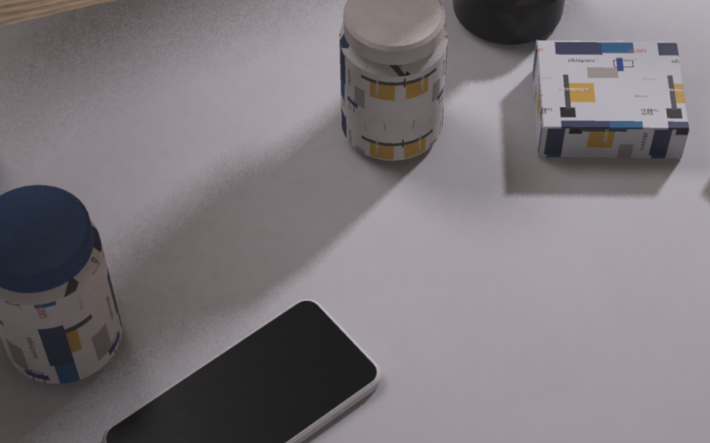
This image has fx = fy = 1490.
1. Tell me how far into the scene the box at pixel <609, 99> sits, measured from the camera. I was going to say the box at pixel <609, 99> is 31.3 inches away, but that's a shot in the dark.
Roughly 34.9 inches from the viewpoint.
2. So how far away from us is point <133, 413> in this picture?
About 31 inches from the camera.
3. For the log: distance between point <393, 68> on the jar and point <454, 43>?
Approximately 5.3 inches.
